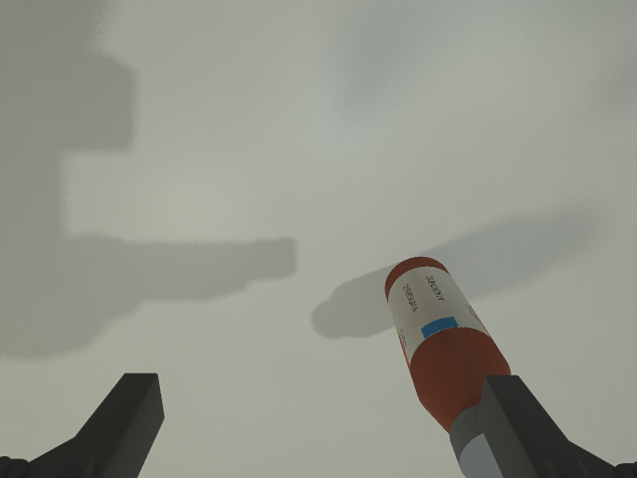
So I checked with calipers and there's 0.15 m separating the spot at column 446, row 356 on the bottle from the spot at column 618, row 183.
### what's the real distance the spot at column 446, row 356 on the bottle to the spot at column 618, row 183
0.15 m

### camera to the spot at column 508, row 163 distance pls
Around 0.231 m

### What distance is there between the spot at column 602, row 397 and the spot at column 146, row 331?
Around 0.301 m

